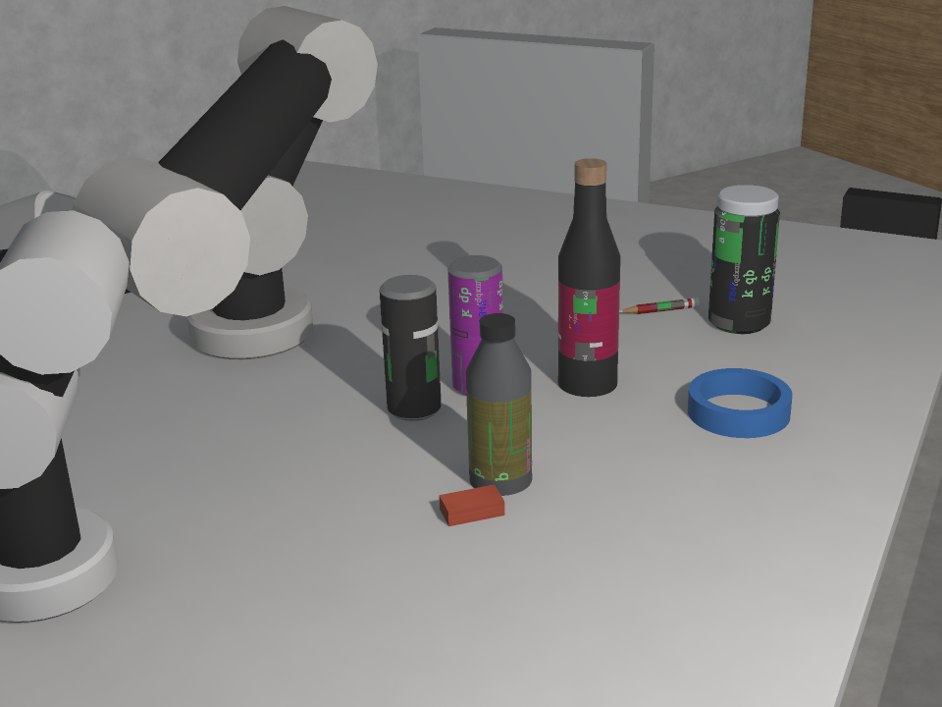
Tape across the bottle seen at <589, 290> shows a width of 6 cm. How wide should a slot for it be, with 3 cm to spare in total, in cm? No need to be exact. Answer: 9 cm
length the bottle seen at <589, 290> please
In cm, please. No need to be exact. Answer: 24 cm
